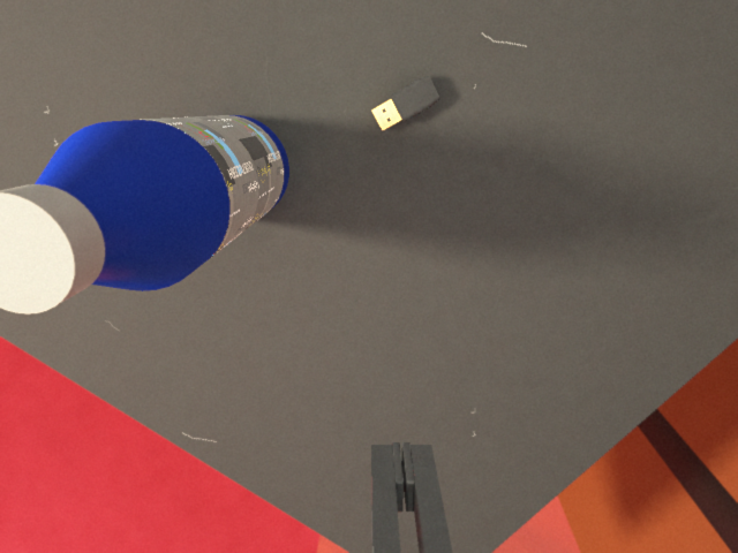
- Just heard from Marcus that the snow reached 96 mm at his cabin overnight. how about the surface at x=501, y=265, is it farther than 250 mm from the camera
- yes
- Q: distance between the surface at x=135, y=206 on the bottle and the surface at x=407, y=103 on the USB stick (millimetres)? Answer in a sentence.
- Measured point to point, the surface at x=135, y=206 on the bottle and the surface at x=407, y=103 on the USB stick are 162 mm apart.
